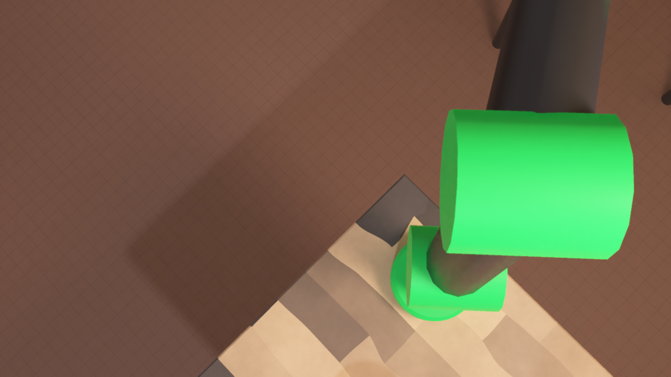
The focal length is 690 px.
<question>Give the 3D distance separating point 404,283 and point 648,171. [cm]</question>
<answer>95.5 centimetres.</answer>
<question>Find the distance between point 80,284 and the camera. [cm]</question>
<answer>146.5 centimetres.</answer>
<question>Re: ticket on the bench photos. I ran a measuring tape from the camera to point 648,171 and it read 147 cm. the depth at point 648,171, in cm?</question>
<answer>147 centimetres.</answer>
